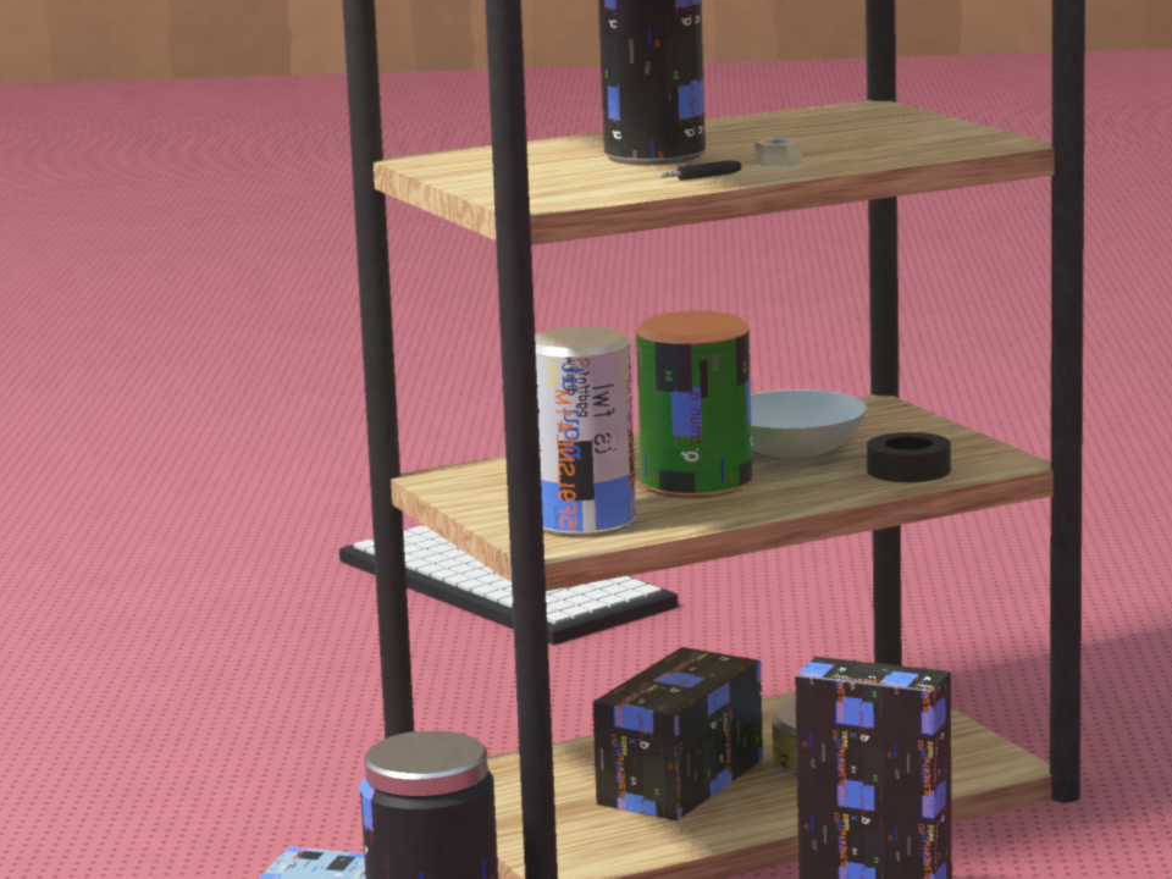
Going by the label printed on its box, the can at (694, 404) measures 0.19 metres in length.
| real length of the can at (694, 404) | 0.19 metres. |
